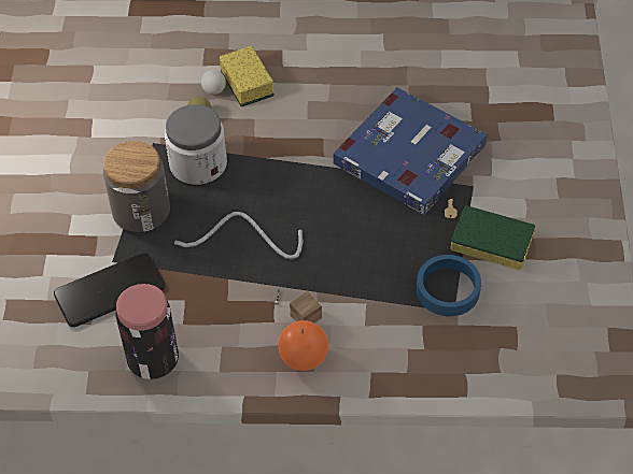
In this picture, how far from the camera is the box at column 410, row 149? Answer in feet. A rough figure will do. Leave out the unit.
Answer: 7
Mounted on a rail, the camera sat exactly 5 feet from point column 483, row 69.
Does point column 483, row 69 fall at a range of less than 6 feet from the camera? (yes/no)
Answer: Yes.
